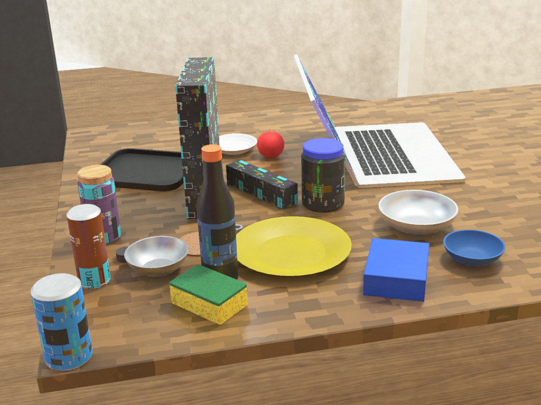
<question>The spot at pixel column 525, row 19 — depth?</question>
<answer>about 405.2 centimeters</answer>
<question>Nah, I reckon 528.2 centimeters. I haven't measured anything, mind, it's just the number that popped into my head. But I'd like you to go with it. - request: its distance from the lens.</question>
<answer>about 405.2 centimeters</answer>
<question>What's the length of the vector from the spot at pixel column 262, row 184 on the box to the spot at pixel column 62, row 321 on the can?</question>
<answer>about 58.7 centimeters</answer>
